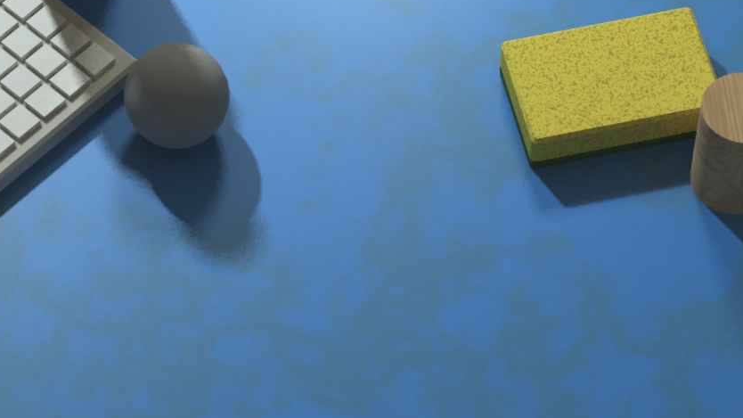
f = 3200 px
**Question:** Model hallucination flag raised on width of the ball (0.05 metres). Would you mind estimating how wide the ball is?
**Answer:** 0.06 metres or so.

